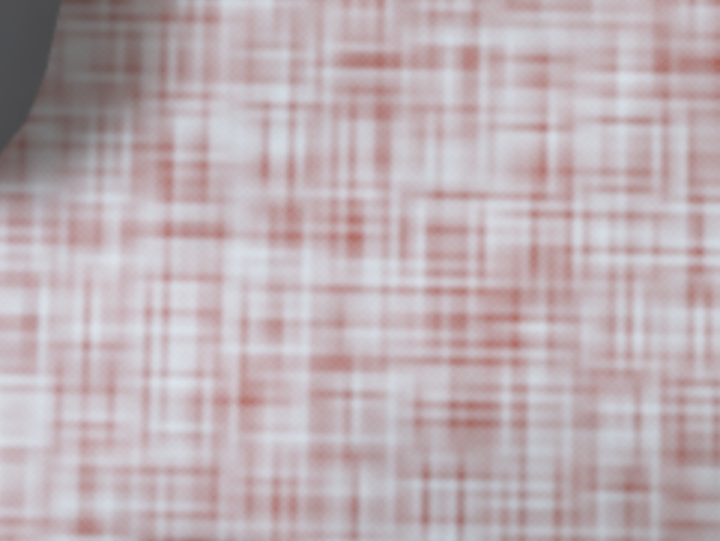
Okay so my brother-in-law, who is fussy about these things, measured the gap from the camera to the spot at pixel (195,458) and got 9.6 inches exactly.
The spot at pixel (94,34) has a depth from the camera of 9.8 inches.
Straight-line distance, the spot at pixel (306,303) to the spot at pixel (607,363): 2.6 inches.
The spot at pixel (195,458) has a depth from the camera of 9.6 inches.
